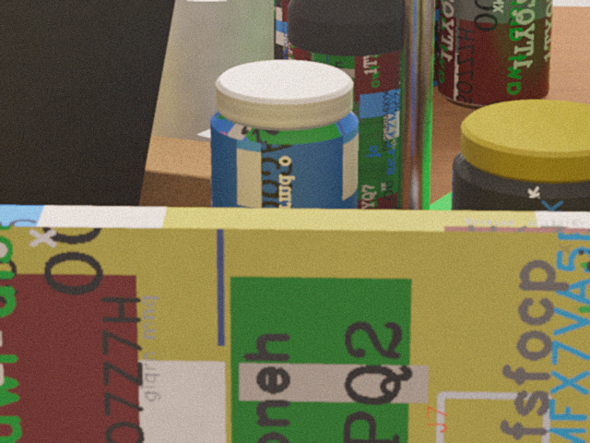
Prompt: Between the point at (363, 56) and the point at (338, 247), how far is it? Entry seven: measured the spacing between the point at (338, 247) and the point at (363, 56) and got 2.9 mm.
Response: It looks closer to 437 mm, so I'd double-check that 2.9 mm.

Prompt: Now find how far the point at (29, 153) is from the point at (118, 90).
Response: 55 mm

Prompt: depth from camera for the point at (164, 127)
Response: 1338 mm

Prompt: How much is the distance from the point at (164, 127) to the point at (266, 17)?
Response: 91 mm

